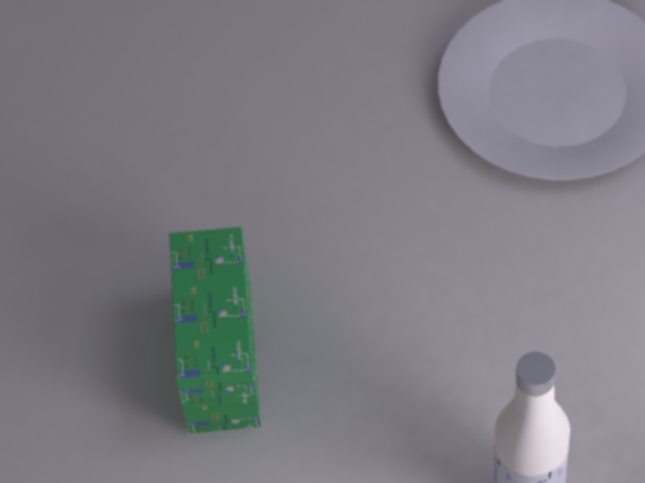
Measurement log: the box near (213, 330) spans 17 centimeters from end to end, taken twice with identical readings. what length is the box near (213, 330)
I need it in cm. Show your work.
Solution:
True size = 17.0 cm (your figure)
No estimate is needed, so the answer is 17.0 cm.
